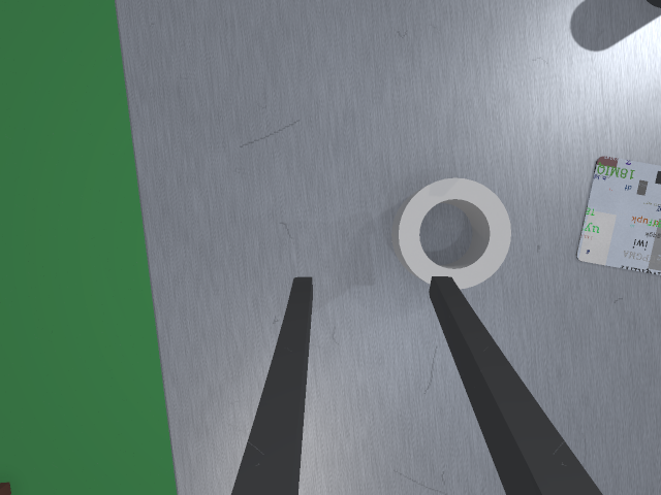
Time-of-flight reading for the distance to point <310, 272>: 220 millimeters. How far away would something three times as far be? That would be 660 millimeters.
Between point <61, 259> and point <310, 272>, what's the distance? 1696 millimeters
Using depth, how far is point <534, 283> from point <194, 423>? I get 256 millimeters.
